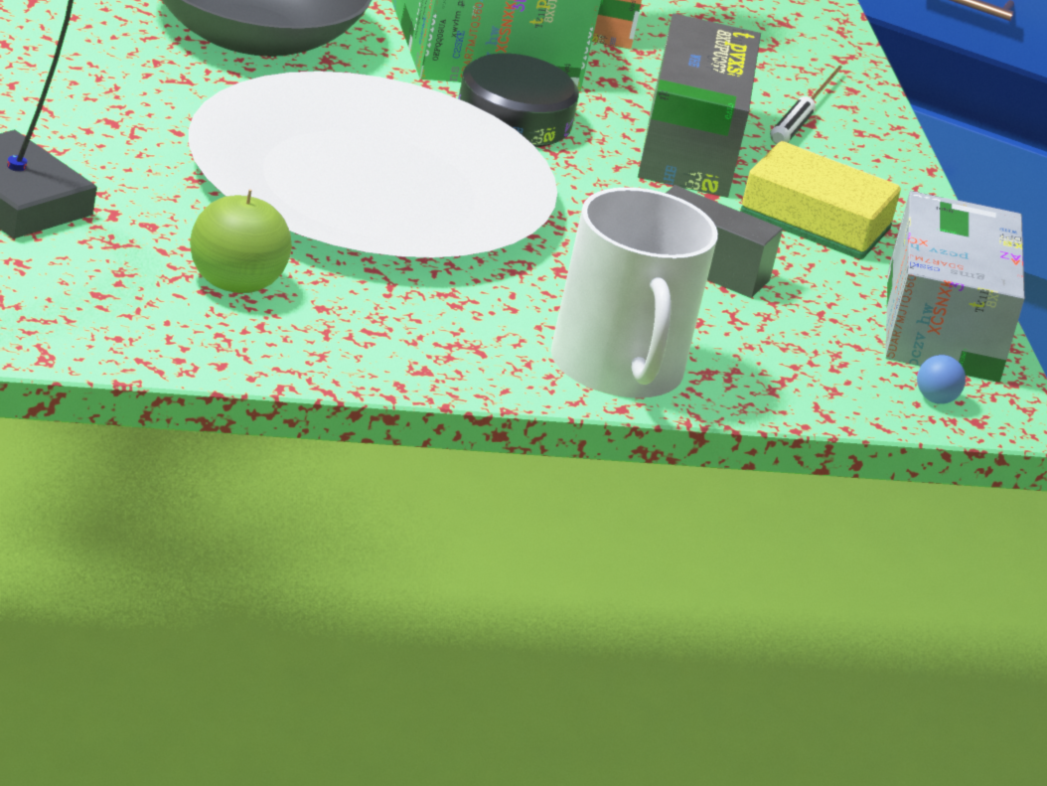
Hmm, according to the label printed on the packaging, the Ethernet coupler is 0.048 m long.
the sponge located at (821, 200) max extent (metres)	0.11
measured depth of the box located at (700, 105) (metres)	2.96
